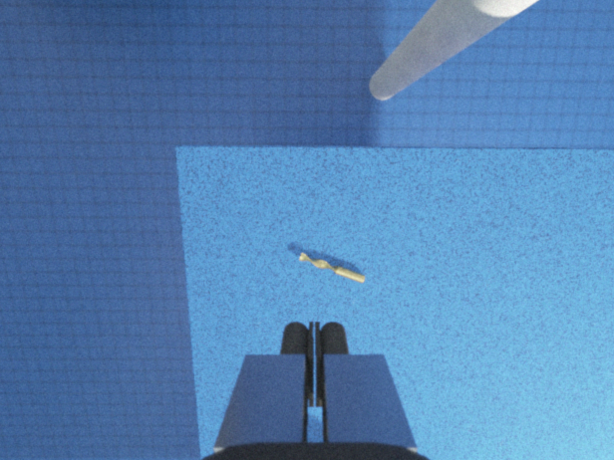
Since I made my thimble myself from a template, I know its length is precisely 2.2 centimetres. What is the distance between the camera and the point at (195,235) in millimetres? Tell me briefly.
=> The depth of the point at (195,235) is 396 mm.
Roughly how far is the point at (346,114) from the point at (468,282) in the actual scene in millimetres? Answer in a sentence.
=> The point at (346,114) and the point at (468,282) are 825 mm apart.
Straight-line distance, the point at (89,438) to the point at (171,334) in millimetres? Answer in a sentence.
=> A straight line from the point at (89,438) to the point at (171,334) would be 606 mm long.
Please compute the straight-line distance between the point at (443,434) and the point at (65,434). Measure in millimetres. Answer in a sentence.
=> Going straight from the point at (443,434) to the point at (65,434) covers 1593 mm.
